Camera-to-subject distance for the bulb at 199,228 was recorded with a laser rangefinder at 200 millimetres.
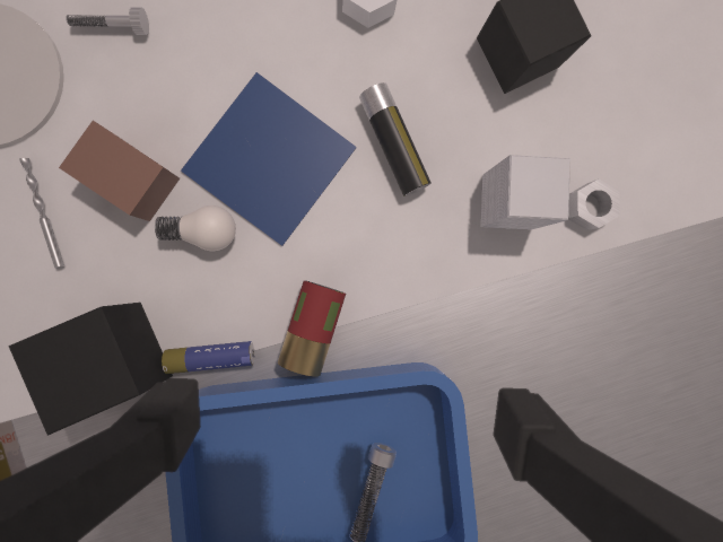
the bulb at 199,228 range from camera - 200 millimetres
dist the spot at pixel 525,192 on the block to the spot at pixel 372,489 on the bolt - 147 millimetres
